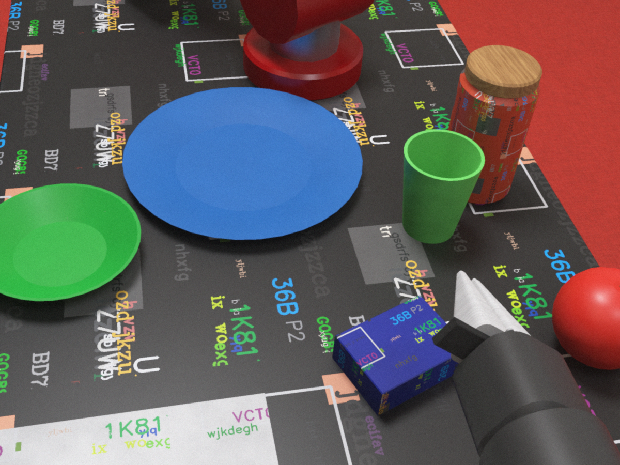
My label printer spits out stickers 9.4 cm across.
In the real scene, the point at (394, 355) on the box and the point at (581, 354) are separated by 14.8 cm, point to point.
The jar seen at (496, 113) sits 70.8 cm from the camera.
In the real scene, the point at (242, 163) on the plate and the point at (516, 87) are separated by 28 cm, point to point.
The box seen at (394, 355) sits 61.5 cm from the camera.
